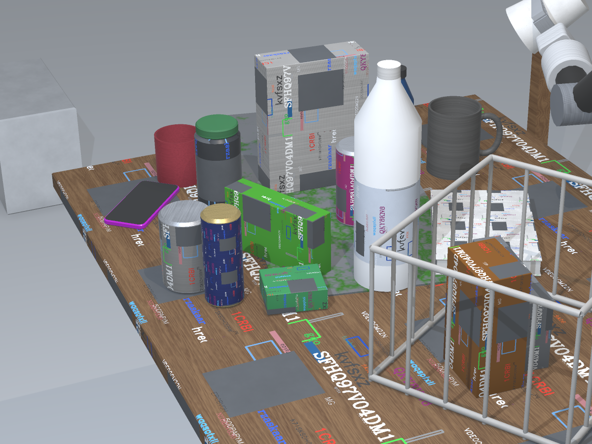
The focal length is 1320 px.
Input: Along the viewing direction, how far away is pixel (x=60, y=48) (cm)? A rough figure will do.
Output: 492cm.
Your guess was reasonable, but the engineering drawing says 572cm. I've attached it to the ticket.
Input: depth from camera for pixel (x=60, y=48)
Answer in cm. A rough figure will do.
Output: 572cm.
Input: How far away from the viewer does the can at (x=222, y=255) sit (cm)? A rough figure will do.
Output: 200cm.
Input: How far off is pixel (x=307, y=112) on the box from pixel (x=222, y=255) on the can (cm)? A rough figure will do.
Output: 43cm.
